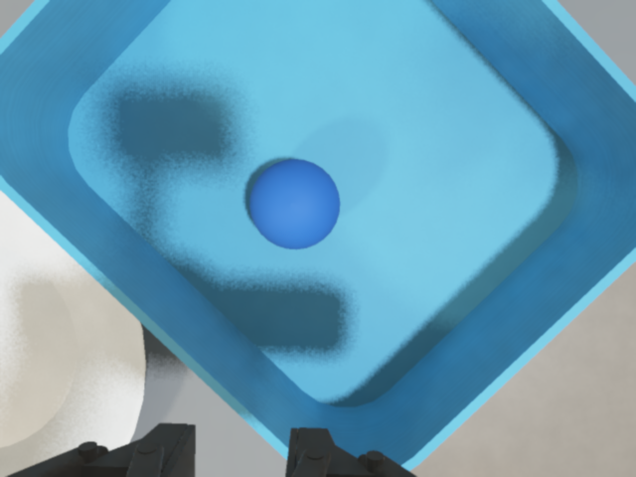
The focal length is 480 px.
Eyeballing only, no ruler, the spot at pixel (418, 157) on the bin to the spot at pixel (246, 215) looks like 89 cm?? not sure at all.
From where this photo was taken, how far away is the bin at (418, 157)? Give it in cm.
24.7 cm.
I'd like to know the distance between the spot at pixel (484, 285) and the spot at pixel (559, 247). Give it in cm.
4.1 cm.
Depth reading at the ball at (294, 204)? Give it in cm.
20.7 cm.
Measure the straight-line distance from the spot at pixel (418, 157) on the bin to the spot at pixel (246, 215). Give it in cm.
9.4 cm.
